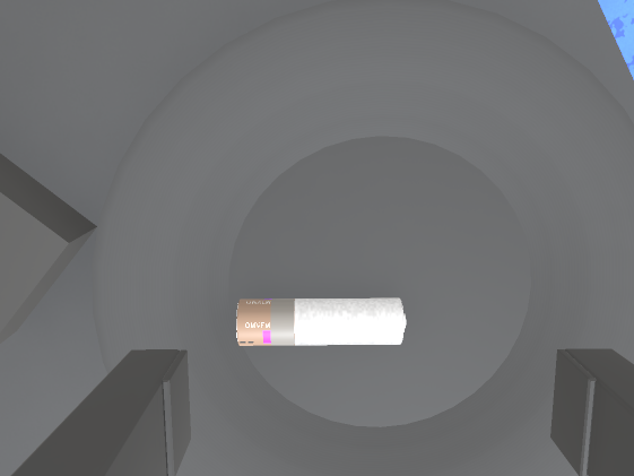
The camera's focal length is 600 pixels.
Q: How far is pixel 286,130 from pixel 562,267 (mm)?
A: 95 millimetres
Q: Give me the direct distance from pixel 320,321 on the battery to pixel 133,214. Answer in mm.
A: 62 millimetres
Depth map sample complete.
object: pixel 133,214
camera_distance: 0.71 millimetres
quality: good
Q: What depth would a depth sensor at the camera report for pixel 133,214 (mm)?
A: Roughly 172 millimetres. The 0.71 millimetres figure must have the wrong number or unit.
